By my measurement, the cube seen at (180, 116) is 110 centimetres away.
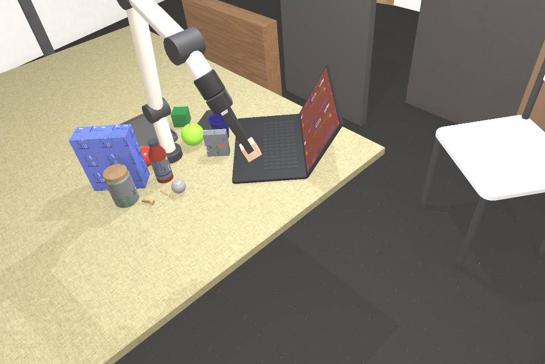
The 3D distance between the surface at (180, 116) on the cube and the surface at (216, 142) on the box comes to 17.5 centimetres.
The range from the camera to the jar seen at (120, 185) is 86.3 centimetres.
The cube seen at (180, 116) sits 110 centimetres from the camera.
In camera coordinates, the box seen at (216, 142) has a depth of 98.8 centimetres.
